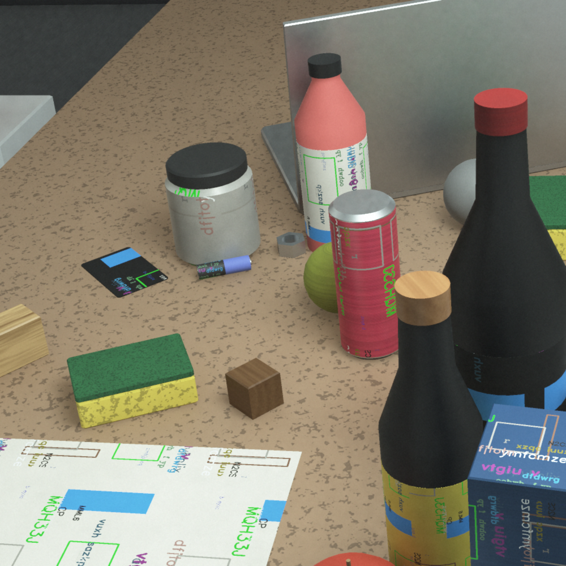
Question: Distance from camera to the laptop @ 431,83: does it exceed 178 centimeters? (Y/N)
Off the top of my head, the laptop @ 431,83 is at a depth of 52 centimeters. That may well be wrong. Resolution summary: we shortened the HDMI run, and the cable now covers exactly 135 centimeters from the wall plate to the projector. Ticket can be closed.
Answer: N

